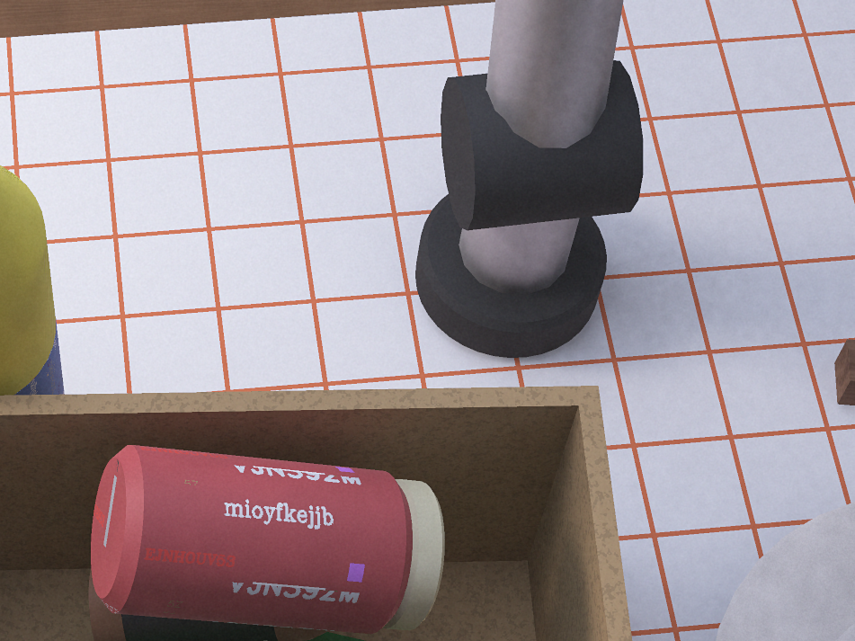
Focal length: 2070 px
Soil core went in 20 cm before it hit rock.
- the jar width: 7.1 cm
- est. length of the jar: 15.4 cm
